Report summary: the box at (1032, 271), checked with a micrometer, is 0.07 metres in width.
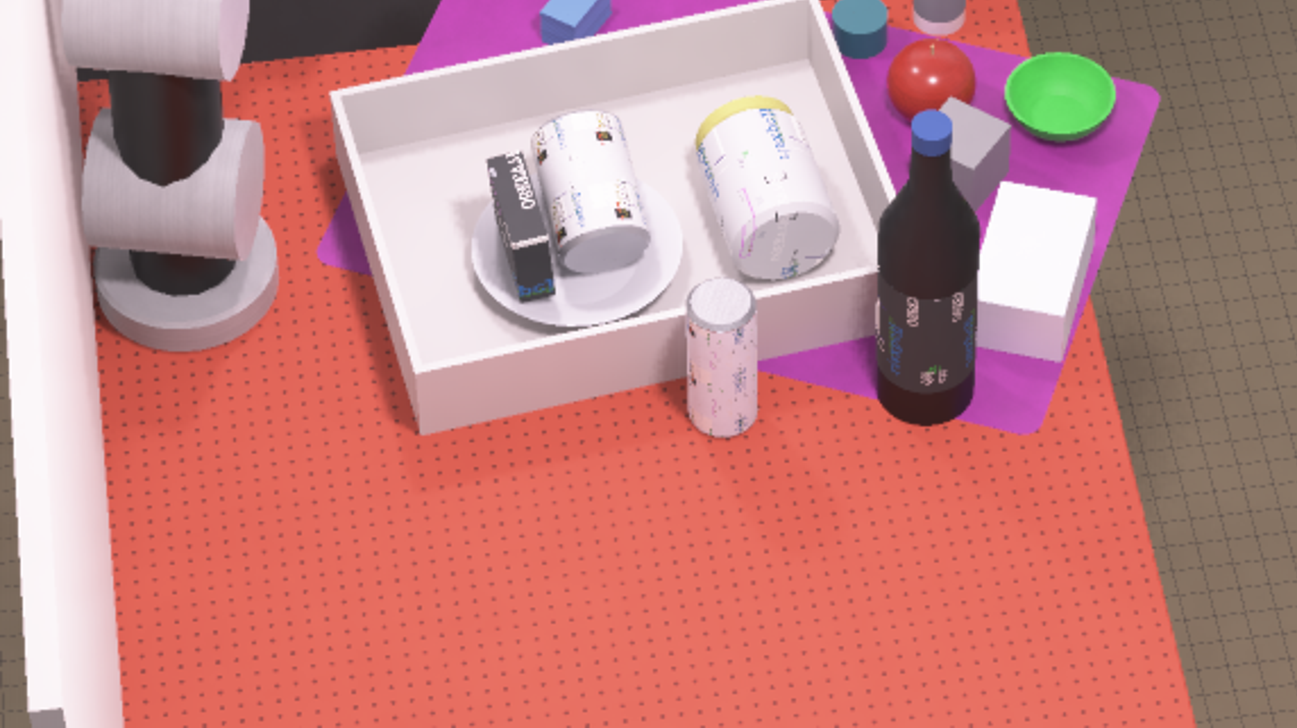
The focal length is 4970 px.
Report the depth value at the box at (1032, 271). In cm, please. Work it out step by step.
Physical size = 7.0 cm (as stated)
Edge pixels: (981, 262), (1083, 281)
Apparent size = sqrt((1083 - 981)^2 + (281 - 262)^2) = 104 px
Distance from the camera = focal length * physical size / apparent size = 4970 * 7.0 / 104 = 334.5 cm
